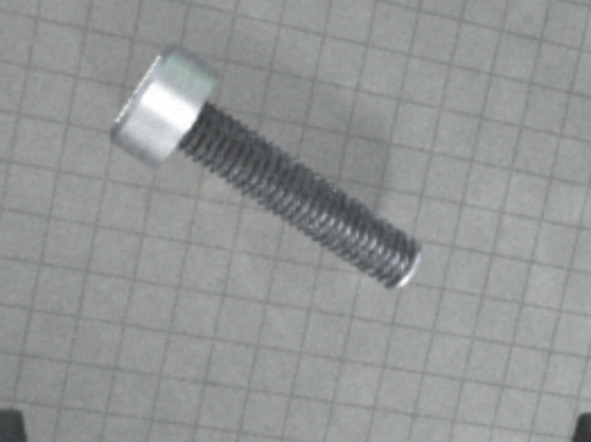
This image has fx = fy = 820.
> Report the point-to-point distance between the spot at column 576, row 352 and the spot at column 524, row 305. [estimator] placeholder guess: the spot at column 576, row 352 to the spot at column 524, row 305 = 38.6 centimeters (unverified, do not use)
Approx. 2.3 centimeters
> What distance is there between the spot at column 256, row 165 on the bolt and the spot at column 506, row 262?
Approx. 8.9 centimeters
